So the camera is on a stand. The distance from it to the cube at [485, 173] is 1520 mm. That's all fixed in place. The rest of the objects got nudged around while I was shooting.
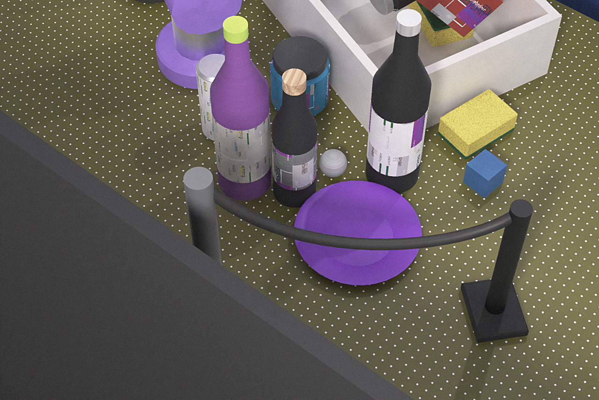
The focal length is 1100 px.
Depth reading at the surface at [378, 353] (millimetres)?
1397 mm
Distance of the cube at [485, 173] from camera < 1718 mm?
Yep
